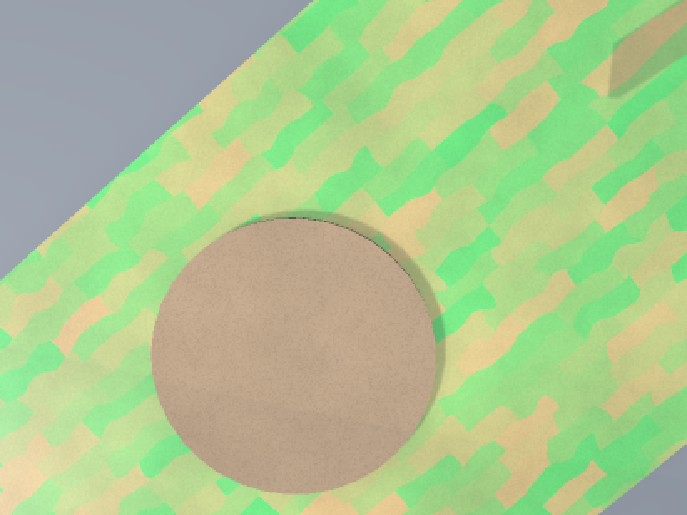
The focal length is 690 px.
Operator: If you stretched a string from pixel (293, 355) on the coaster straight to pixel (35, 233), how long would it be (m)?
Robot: 0.103
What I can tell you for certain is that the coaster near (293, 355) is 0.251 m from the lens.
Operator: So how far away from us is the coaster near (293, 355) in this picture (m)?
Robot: 0.251
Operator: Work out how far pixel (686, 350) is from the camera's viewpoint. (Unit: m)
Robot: 0.248
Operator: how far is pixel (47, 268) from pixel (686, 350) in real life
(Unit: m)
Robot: 0.234
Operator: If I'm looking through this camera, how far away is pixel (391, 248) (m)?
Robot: 0.248
